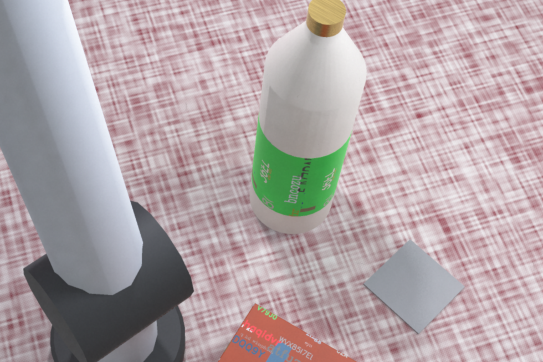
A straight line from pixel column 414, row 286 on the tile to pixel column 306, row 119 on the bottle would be 26 centimetres long.
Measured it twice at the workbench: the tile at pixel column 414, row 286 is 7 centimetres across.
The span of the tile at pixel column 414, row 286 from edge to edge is 7 centimetres.
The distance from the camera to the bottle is 79 centimetres.
